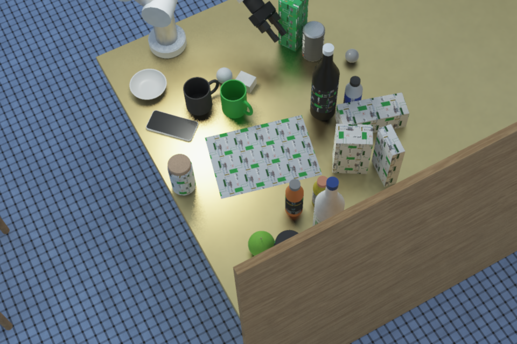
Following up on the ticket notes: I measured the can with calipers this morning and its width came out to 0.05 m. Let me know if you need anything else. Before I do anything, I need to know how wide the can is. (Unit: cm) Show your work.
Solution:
Real span = 5.0 cm (given)
No estimate is needed, so the answer is 5.0 cm.
